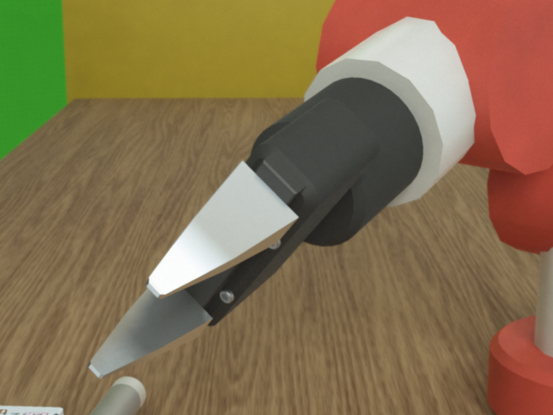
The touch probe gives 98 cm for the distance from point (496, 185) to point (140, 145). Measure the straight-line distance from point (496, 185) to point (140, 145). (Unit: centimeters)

98 cm

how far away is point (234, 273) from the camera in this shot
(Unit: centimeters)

42.6 cm

